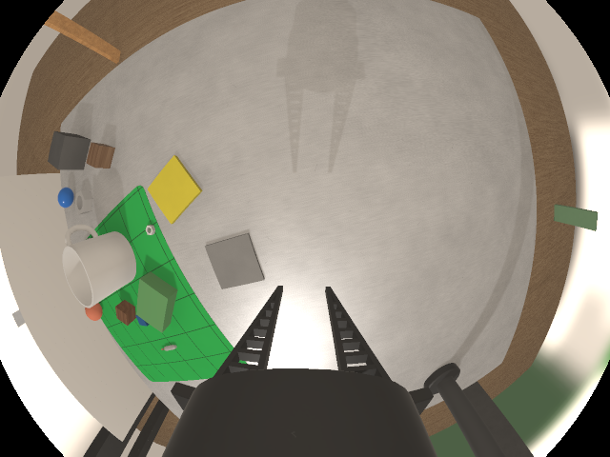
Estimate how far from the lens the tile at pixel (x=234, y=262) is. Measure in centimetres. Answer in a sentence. The tile at pixel (x=234, y=262) has a depth from the camera of 23.9 cm.
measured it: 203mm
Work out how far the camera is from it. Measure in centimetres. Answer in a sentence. The depth at the tile at pixel (x=234, y=262) is 20.3 cm.
